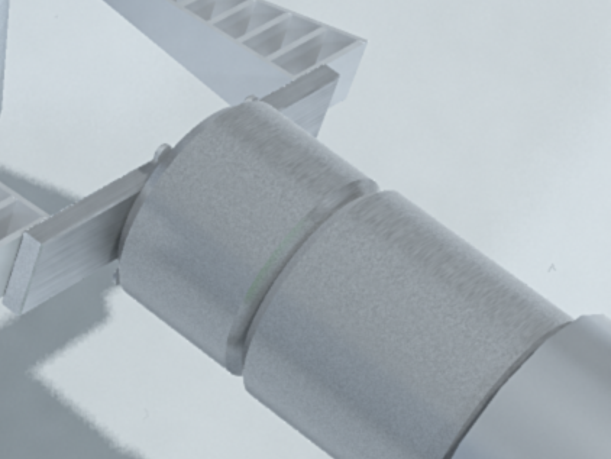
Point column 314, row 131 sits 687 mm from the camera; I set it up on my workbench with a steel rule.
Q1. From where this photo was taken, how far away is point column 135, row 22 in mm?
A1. Measured from the camera, point column 135, row 22 is 697 mm away.

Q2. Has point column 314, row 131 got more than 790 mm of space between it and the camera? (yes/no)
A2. no

